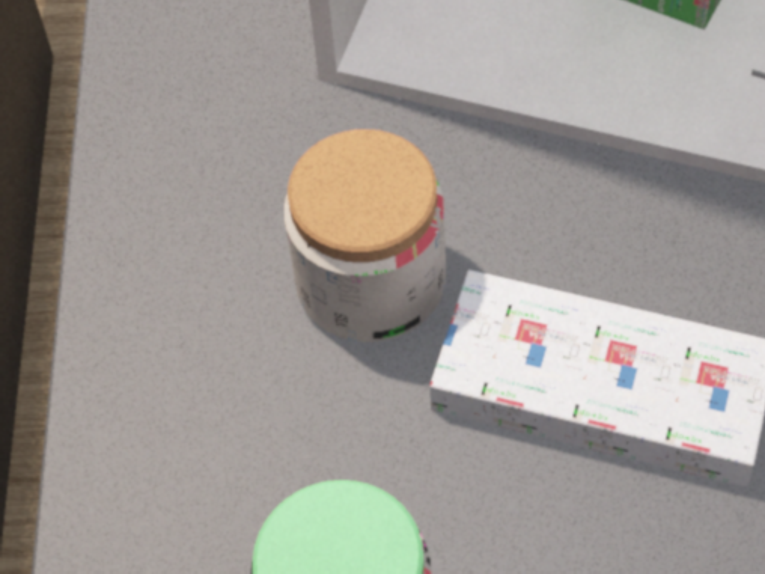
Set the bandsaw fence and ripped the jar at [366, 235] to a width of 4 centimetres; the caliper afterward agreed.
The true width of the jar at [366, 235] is 4 centimetres.
